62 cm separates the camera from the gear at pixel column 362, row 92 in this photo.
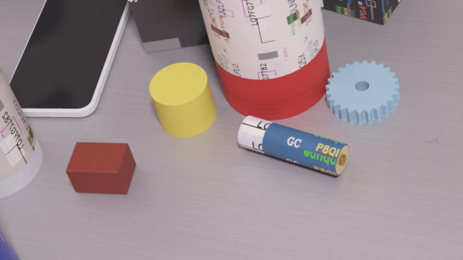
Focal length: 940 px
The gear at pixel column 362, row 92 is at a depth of 62 cm.
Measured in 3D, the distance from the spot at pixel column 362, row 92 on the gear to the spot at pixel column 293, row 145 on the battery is 6.6 cm.
